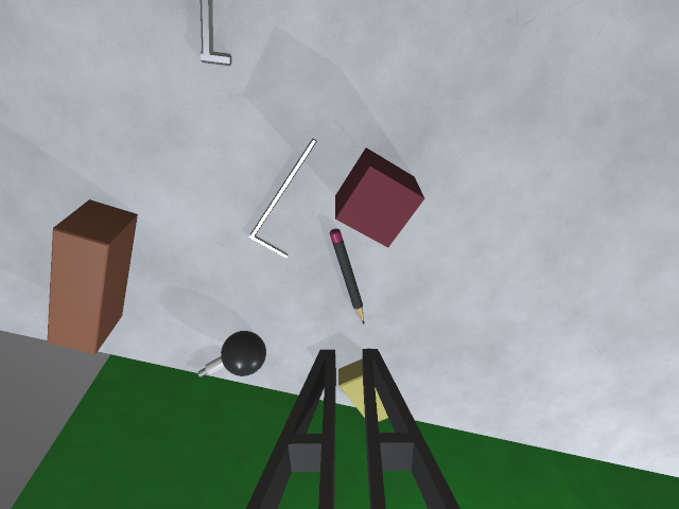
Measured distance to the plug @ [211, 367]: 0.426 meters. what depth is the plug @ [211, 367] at The camera is 0.426 meters from the plug @ [211, 367].
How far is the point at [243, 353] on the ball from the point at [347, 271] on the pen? 0.117 meters
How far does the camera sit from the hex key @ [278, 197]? 0.347 meters from the camera.
